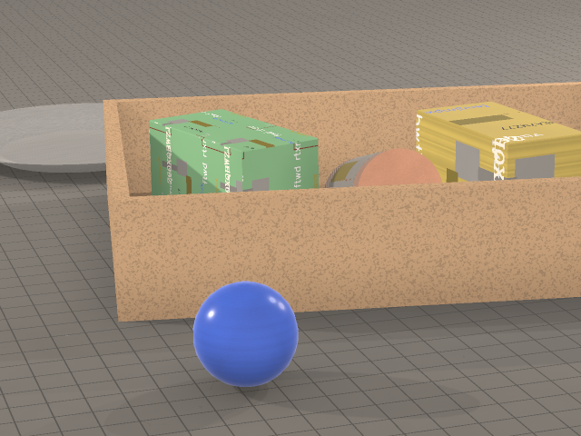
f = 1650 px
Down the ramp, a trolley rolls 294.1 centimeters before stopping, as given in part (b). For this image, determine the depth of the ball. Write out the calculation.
Physical span ≈ 5.5 cm
Endpoints: (193, 334), (297, 334)
Span in pixels = 297 - 193 = 104 px
Depth = focal length * physical span / span in pixels = 1650 * 5.5 / 104 = 87.3 cm
